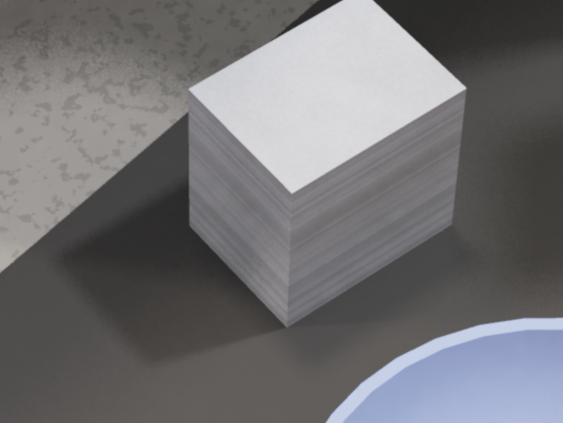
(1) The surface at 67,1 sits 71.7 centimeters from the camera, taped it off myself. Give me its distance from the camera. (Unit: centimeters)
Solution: 71.7
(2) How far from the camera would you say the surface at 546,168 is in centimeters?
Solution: 68.7
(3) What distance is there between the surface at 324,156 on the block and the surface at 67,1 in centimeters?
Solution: 11.9
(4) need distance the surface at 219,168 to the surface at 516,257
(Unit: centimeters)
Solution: 7.7
